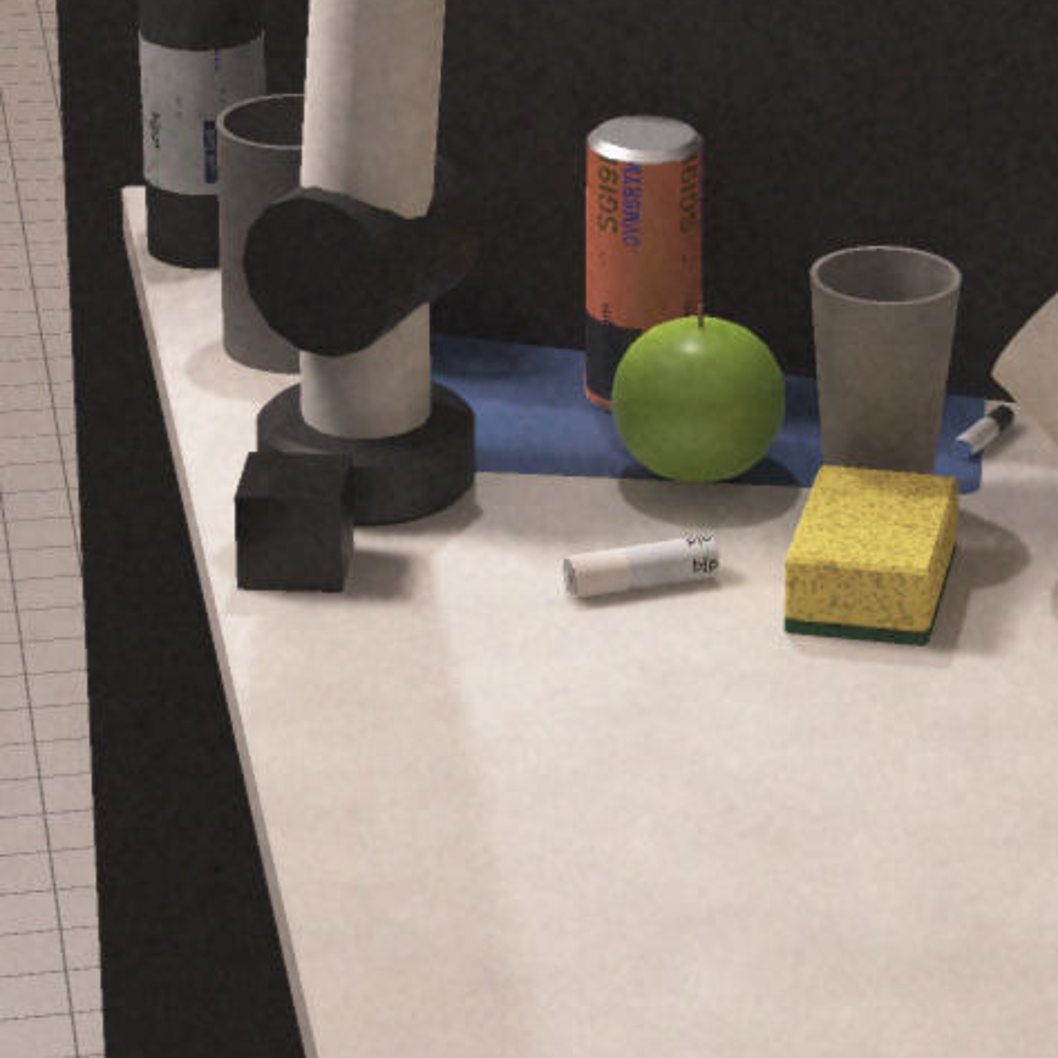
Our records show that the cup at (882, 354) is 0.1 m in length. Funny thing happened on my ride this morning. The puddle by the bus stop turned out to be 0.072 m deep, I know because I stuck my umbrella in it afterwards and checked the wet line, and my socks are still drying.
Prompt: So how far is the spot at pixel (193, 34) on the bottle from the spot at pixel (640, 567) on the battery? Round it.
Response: Roughly 0.4 m.

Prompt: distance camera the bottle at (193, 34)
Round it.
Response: Roughly 2.1 m.

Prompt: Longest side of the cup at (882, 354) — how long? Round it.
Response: 0.1 m.

